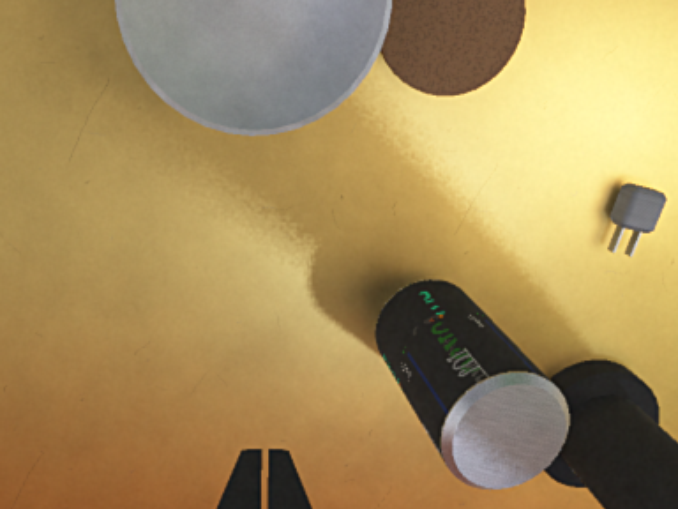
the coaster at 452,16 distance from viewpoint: 41 centimeters.
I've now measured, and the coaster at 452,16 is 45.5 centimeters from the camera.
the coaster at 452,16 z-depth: 45.5 centimeters.
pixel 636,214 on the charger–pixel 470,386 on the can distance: 20.2 centimeters.
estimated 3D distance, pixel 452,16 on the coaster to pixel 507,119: 7.9 centimeters.
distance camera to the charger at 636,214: 52 centimeters.
